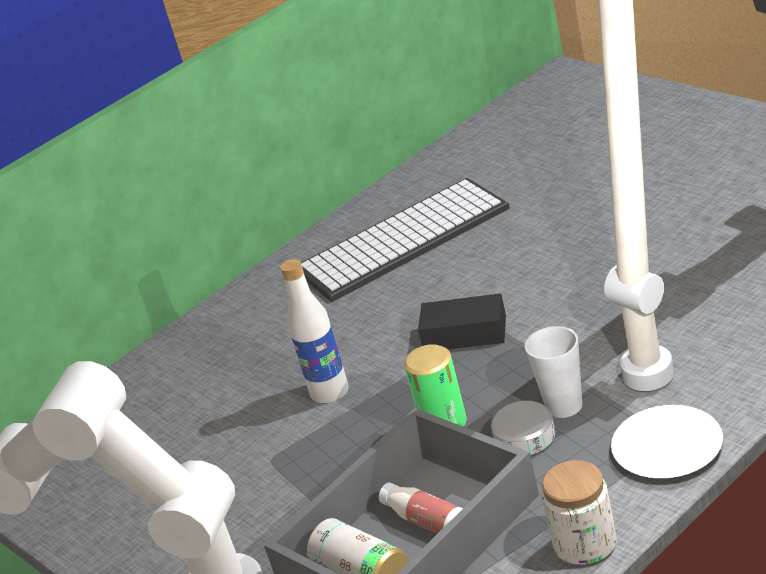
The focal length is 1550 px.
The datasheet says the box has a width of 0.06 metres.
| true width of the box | 0.06 metres |
